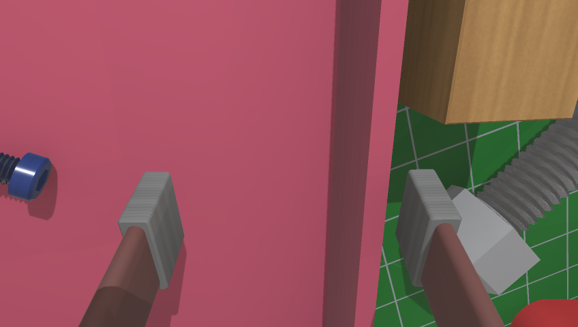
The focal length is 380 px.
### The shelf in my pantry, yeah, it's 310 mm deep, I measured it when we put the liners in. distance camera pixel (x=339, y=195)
Depth: 119 mm.

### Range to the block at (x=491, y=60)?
About 85 mm from the camera.

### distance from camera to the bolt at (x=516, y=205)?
119 mm or so.

